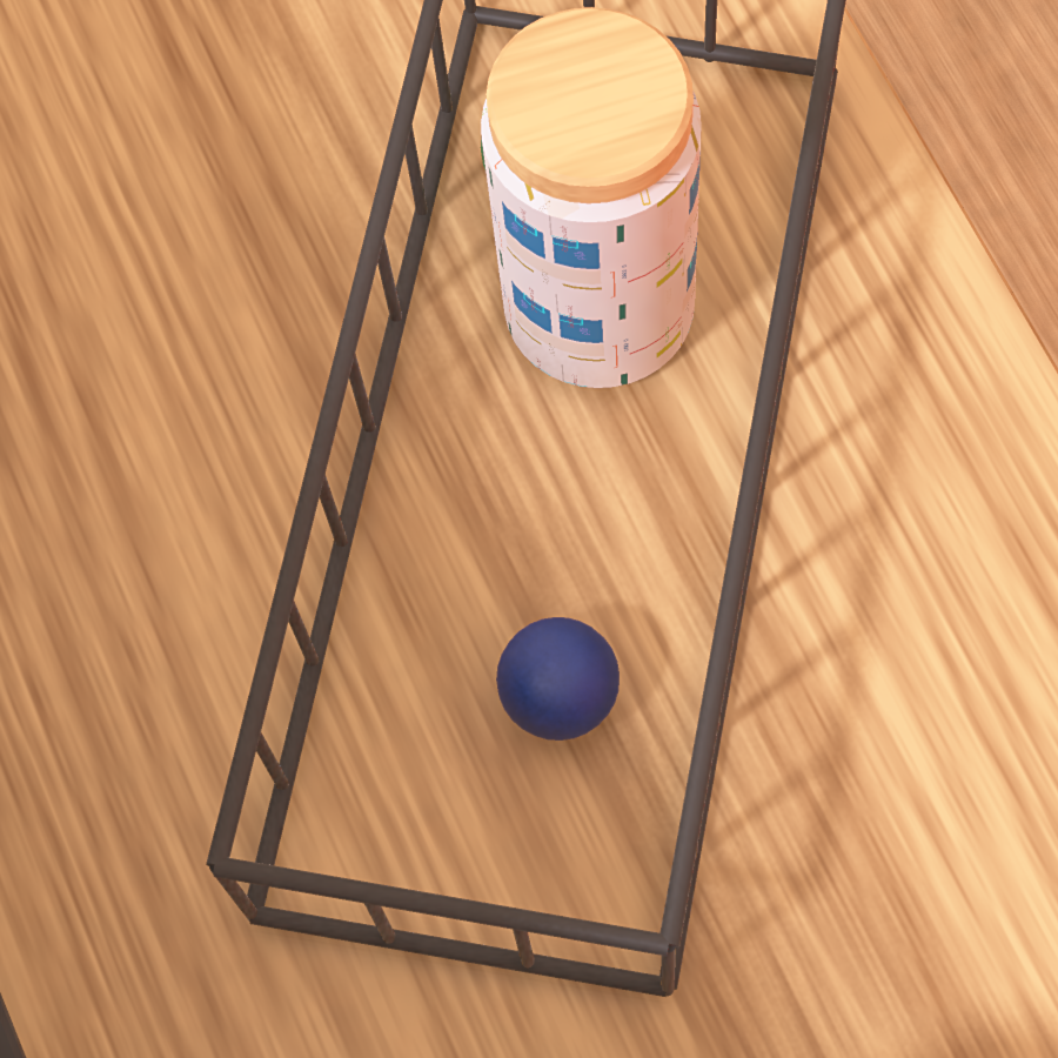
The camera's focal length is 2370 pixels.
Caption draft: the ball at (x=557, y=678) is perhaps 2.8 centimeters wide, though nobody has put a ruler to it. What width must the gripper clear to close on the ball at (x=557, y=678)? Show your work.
Depth ≈ 81.2 cm
Edges: (496, 678), (618, 678)
Apparent size = 618 − 496 = 122 px
Physical size = depth × apparent size ÷ focal length = 81.2 × 122 ÷ 2370 = 4.2 cm
